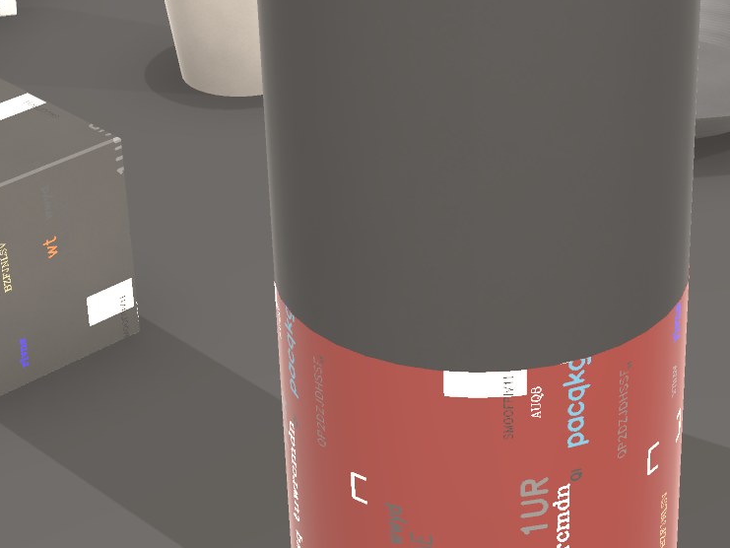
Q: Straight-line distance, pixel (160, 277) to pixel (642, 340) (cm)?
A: 36.6
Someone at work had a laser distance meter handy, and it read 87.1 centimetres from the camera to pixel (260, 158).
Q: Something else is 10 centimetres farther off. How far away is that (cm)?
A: 97.1
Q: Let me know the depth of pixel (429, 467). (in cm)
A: 45
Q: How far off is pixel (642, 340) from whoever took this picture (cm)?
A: 44.8
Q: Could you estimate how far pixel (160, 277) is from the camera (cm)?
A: 79.1
